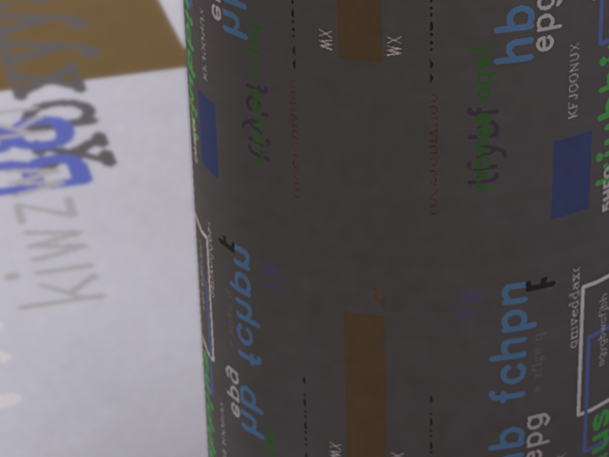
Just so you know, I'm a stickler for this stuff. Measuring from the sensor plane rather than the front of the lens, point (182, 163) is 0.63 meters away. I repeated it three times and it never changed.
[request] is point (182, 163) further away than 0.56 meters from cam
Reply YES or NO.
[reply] YES.
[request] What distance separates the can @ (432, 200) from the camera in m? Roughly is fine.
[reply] Seen from the camera, the can @ (432, 200) lies at a depth of 0.36 meters.
